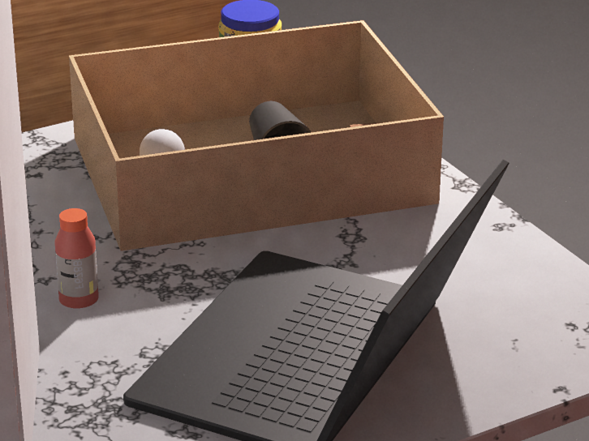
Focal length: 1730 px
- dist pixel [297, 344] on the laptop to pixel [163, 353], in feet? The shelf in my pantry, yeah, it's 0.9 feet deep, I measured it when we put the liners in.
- 0.5 feet
